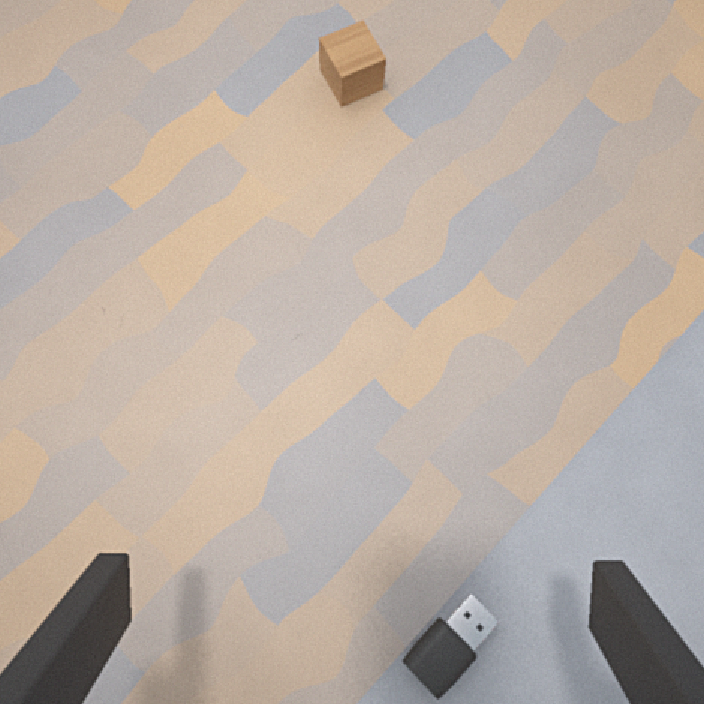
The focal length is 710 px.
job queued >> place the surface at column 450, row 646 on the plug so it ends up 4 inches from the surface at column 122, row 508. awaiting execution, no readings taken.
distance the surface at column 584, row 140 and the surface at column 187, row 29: 6.4 inches.
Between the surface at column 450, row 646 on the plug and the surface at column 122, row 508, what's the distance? 4.4 inches.
